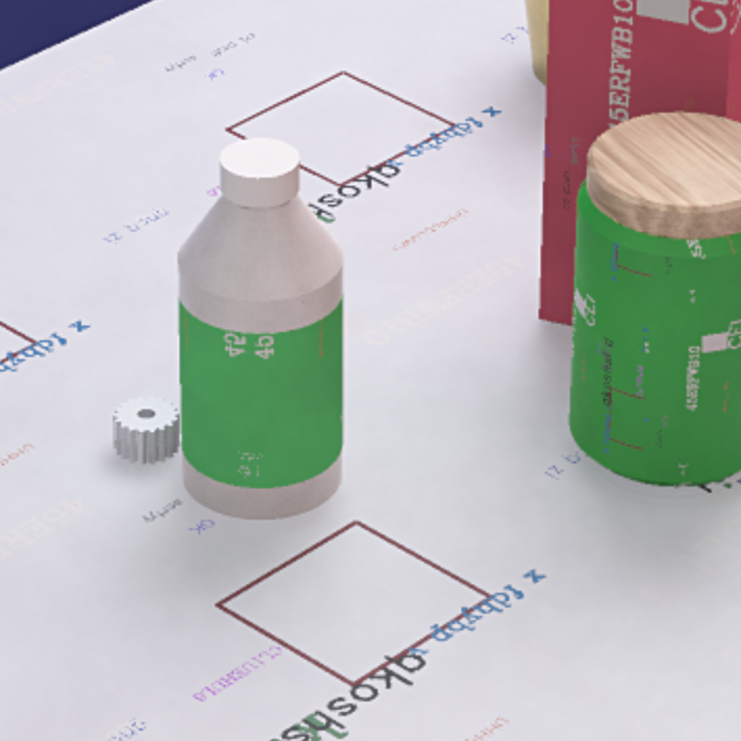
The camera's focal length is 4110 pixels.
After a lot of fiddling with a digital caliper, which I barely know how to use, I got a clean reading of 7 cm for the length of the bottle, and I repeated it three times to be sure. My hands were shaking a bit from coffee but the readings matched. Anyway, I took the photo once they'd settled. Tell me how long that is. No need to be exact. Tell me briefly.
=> The true length of the bottle, not its pixel size, is 7 cm.
